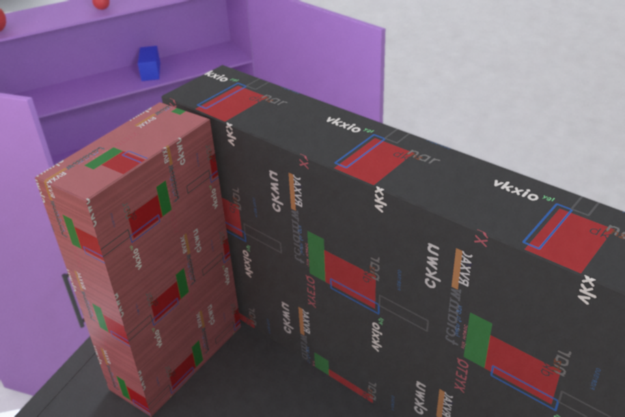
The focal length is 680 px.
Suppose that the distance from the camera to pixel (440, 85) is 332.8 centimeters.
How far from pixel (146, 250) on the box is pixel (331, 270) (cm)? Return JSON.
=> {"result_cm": 10.2}
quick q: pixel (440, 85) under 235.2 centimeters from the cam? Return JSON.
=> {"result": false}
